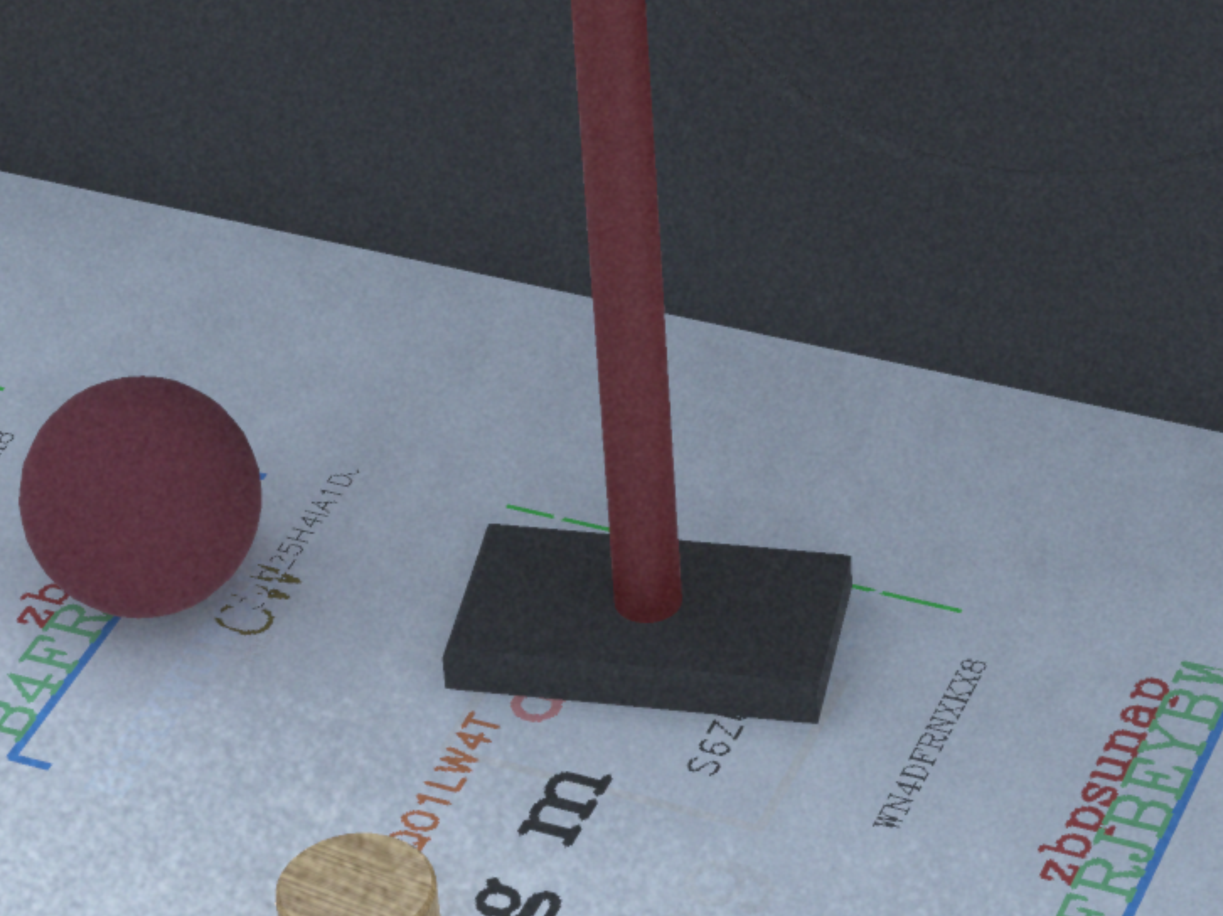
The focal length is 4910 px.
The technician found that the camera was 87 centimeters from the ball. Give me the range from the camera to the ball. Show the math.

Depth = 87.0 cm (given)
Answer: 87.0 cm
